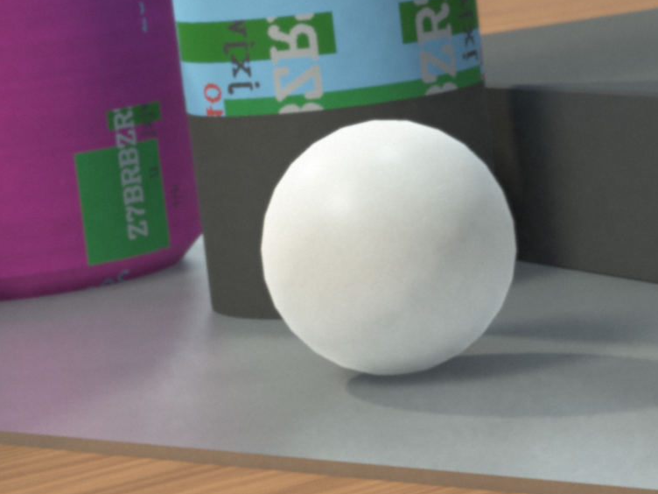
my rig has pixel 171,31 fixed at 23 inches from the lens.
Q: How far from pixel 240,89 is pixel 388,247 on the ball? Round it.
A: Approx. 4 inches
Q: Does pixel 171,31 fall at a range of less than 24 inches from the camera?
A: Yes
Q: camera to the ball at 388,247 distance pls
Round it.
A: Approx. 17 inches
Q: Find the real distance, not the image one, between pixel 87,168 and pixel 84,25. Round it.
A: Approx. 1 inch
